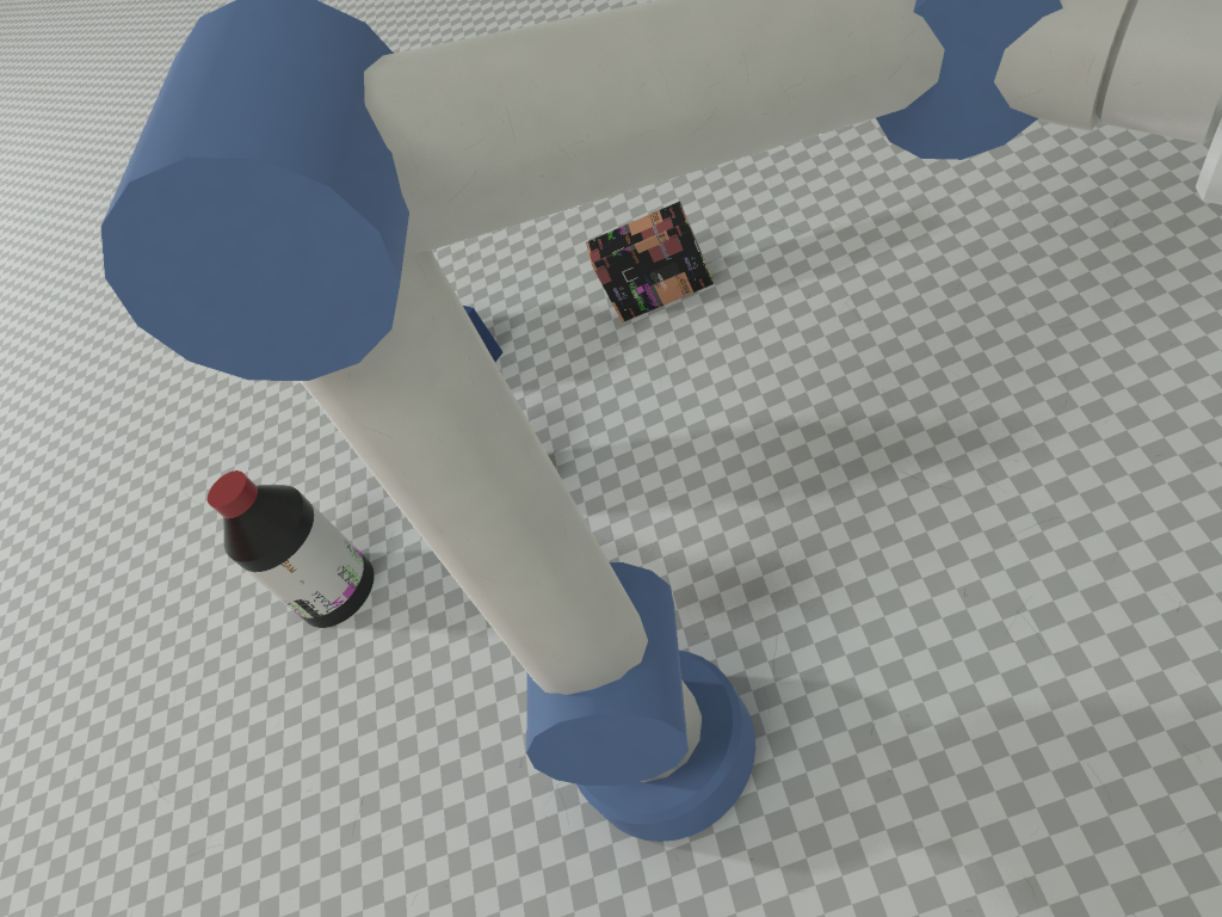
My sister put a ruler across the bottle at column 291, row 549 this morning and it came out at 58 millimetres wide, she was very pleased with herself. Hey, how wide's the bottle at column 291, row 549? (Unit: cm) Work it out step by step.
Actual size ≈ 5.8 cm (as stated)
Answer: 5.8 cm
